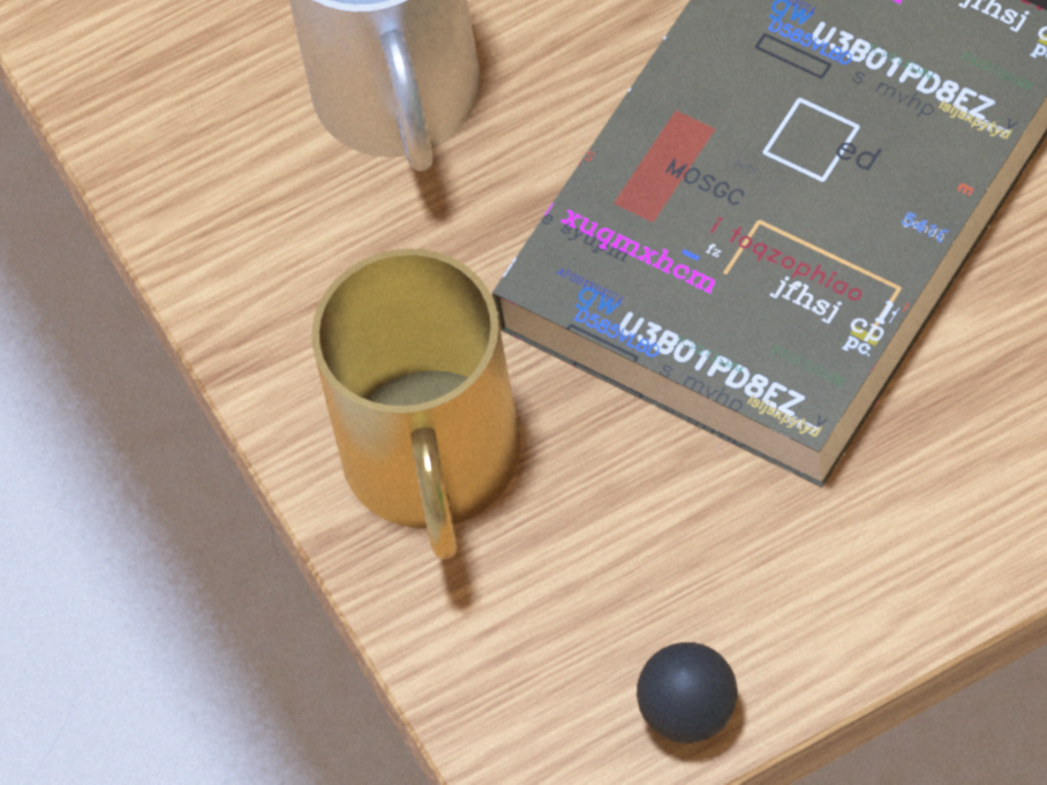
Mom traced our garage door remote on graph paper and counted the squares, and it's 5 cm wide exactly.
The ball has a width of 4 cm.
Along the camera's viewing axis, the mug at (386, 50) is 226 cm out.
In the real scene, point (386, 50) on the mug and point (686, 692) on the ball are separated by 29 cm, point to point.
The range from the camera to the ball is 218 cm.
